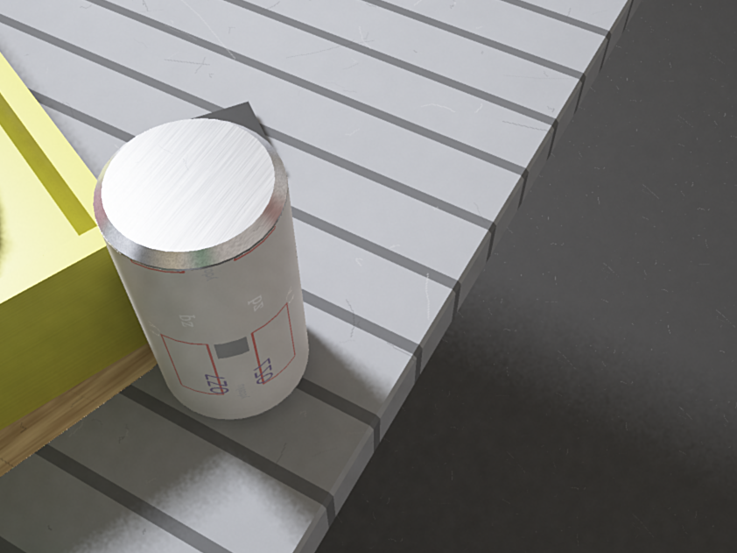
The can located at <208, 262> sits 28 centimetres from the camera.
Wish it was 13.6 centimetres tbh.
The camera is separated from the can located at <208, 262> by 28 centimetres.
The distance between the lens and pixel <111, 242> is 28.5 centimetres.
